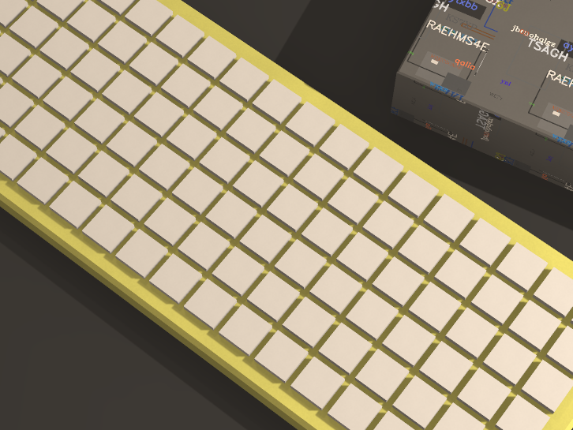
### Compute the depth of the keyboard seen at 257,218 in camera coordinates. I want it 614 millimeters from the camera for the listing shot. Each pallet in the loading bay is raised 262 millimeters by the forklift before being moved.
The depth of the keyboard seen at 257,218 is 594 millimeters.

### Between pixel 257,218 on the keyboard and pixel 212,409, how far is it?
The direct distance between pixel 257,218 on the keyboard and pixel 212,409 works out to 86 millimeters.

